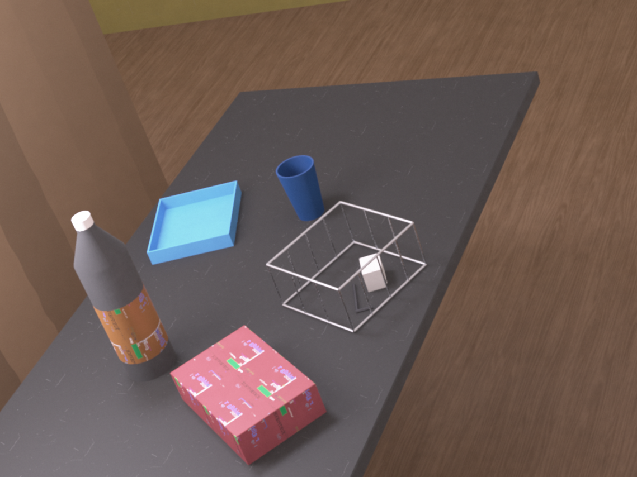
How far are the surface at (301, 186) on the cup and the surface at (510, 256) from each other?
1.15 meters
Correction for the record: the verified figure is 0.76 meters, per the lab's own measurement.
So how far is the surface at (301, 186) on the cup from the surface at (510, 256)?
0.76 meters
